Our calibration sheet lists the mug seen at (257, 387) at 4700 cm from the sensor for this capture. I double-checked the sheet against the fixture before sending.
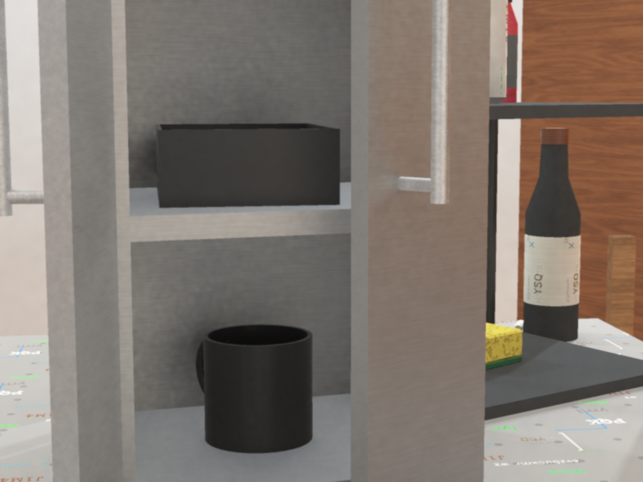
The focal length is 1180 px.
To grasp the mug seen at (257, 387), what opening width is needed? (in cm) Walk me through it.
4700 cm can't be right, so I'll go by the picture.
Distance: about 85.8 cm
Edge pixels: (201, 388), (312, 388)
Apparent span = 312 - 201 = 111 px
Real span = distance * apparent span / focal length = 85.8 * 111 / 1180 = 8.1 cm
